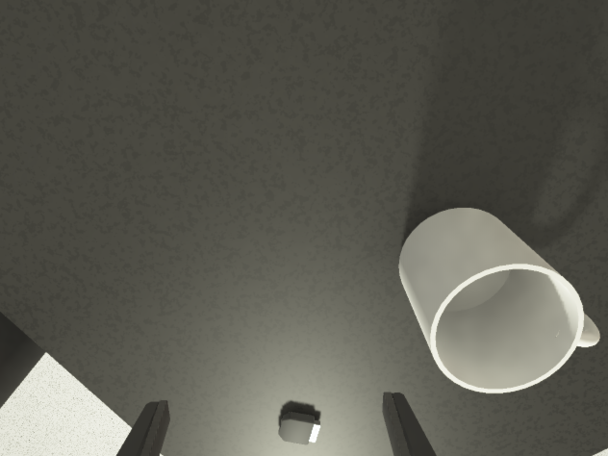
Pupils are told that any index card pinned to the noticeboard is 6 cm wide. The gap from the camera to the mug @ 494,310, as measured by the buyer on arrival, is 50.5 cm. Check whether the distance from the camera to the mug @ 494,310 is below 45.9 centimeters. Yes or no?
no

